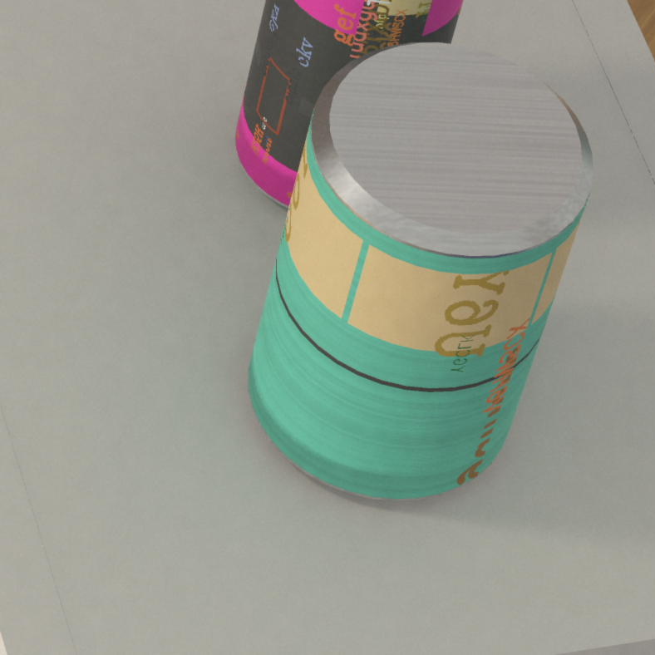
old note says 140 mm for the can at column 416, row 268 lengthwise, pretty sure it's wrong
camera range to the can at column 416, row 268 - 964 mm
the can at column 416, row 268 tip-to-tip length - 126 mm
